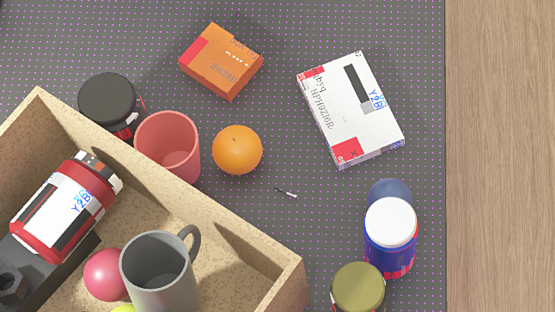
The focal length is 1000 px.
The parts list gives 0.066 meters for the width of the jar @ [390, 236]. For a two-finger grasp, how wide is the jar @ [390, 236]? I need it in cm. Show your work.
True size ~ 6.6 cm (your figure)
So the width is 6.6 cm.
